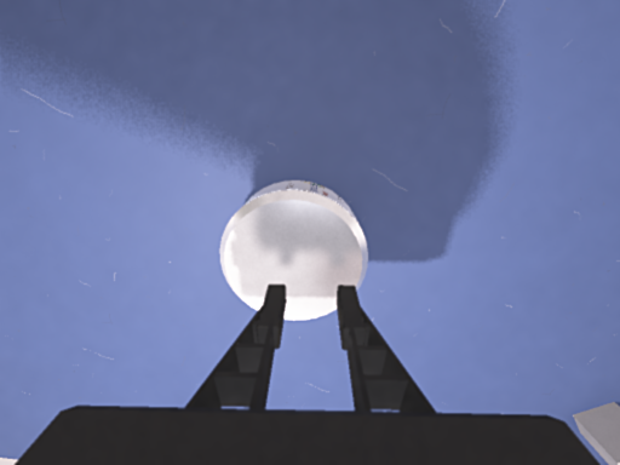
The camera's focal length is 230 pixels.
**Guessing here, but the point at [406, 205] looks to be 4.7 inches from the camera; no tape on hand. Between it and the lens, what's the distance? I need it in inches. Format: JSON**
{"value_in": 6}

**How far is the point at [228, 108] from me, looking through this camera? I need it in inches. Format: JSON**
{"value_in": 5.2}

